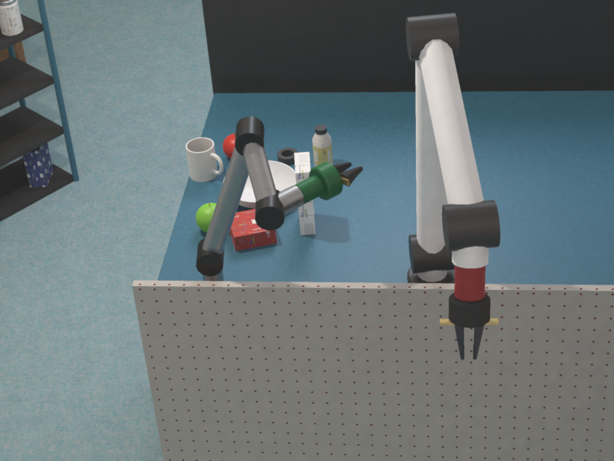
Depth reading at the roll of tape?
3.59 m
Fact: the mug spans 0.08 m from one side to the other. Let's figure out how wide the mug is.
0.08 m
